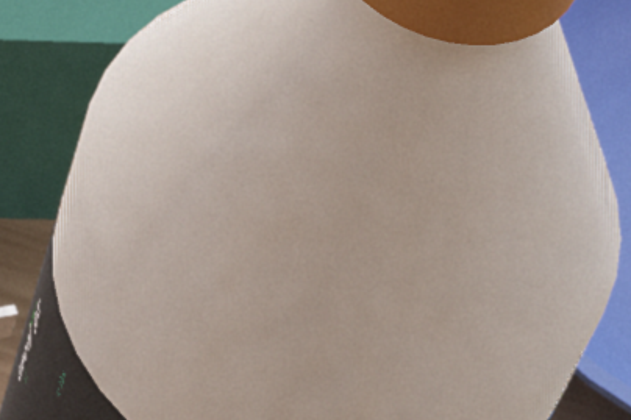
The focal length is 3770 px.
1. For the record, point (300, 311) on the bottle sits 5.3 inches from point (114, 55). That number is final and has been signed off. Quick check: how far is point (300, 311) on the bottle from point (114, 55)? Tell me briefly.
Straight-line distance, point (300, 311) on the bottle to point (114, 55): 5.3 inches.
